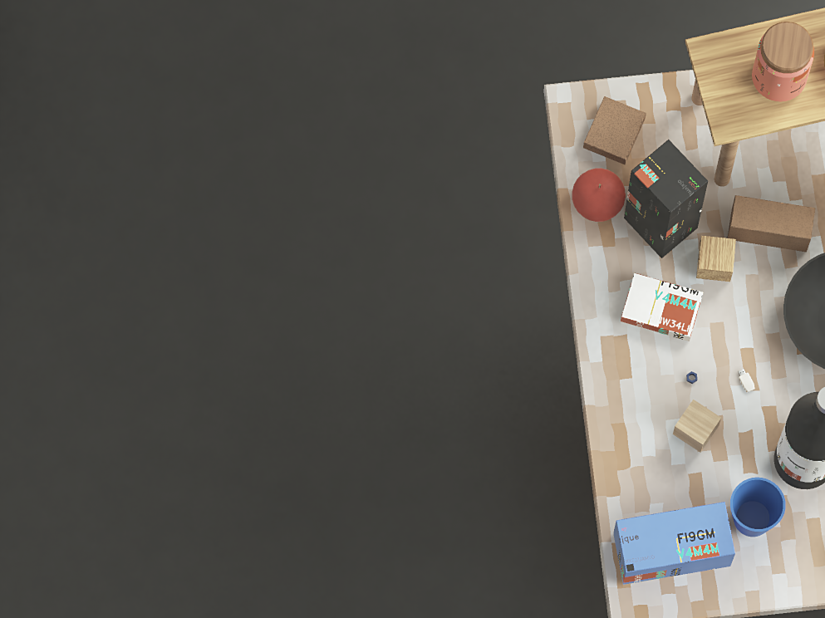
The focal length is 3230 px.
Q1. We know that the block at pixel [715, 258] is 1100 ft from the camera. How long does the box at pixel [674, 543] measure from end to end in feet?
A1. 0.5 ft

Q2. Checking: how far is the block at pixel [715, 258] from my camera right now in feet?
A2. It looks closer to 13.2 ft, so I'd double-check that 1100 ft.

